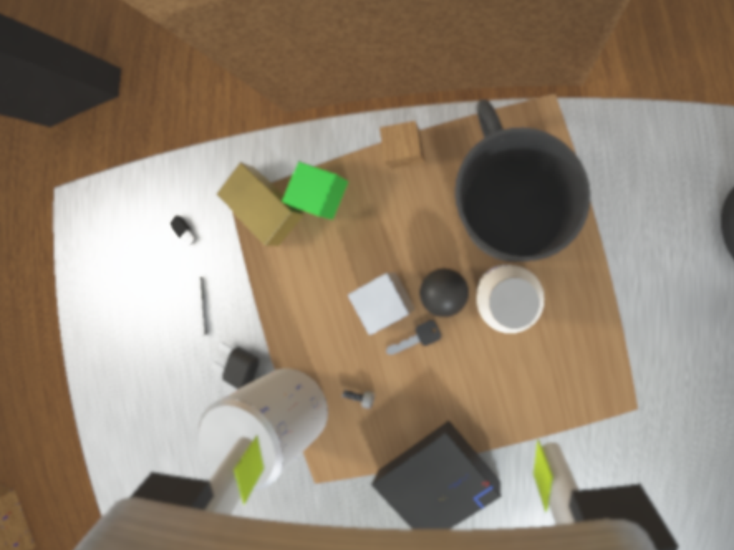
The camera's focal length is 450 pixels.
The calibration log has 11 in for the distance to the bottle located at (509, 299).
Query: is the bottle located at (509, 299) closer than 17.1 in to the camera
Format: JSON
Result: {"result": true}
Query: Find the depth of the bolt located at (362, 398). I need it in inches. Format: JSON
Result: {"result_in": 16.9}
